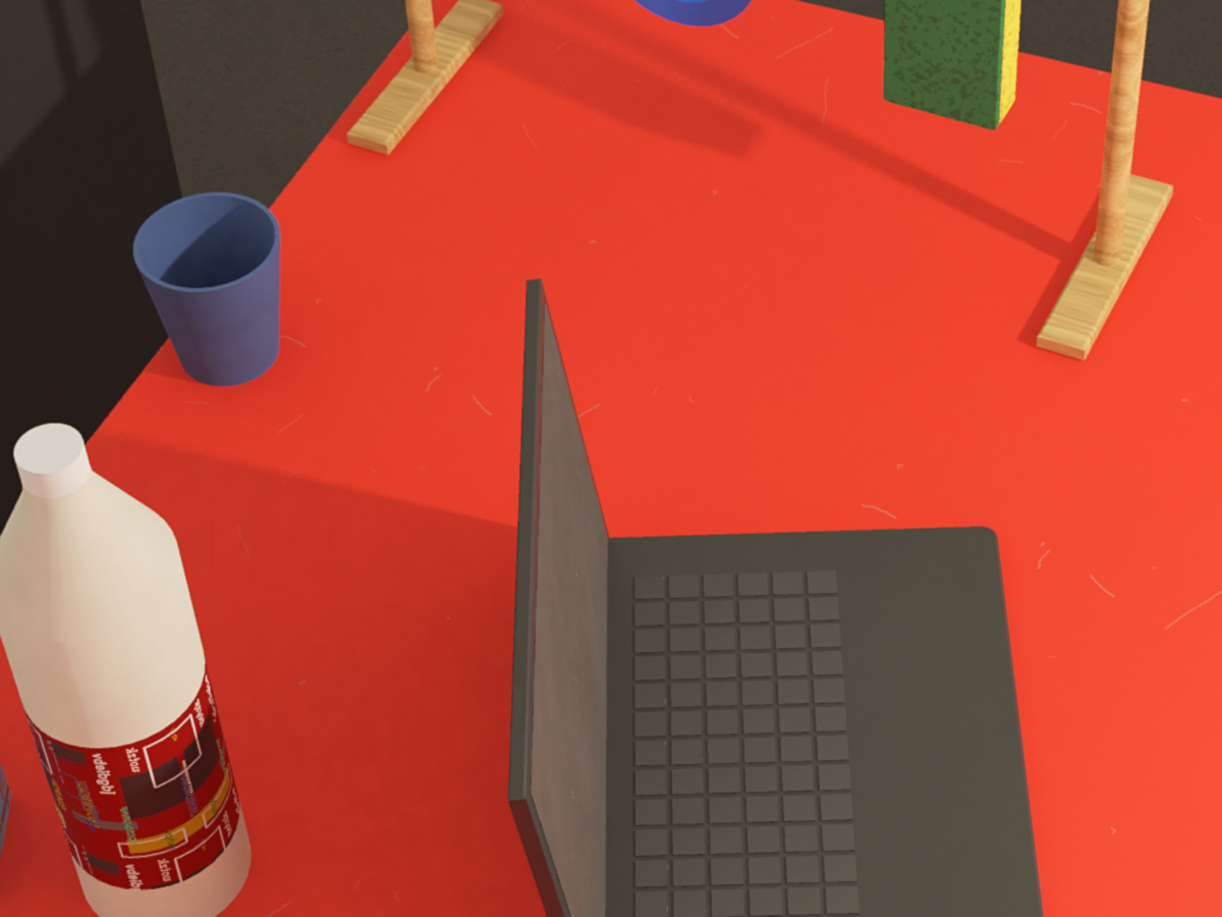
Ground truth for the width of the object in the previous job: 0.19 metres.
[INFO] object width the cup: 0.08 metres
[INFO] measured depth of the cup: 1.7 metres
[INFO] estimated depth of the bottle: 1.29 metres
